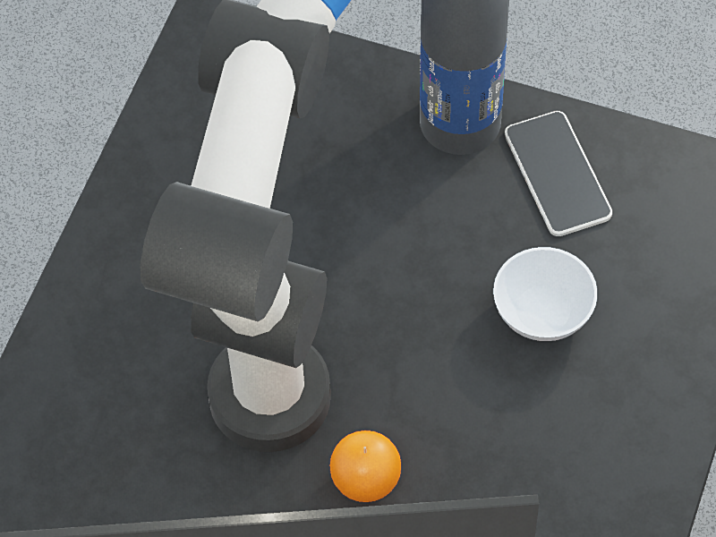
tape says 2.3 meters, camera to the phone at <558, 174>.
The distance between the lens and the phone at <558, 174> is 2.3 meters.
